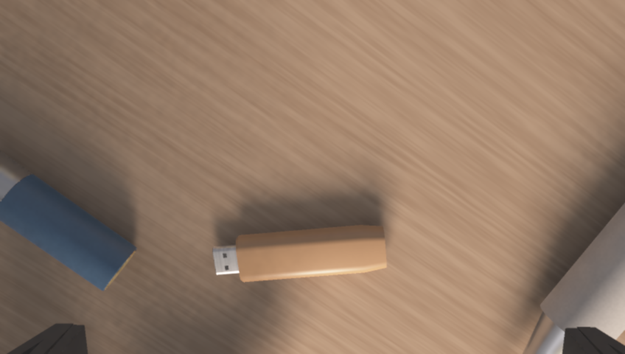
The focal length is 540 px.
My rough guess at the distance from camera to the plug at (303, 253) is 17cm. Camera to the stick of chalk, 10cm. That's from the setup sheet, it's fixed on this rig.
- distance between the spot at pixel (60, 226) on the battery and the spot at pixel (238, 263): 5cm
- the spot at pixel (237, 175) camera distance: 15cm
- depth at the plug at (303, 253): 14cm
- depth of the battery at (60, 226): 14cm
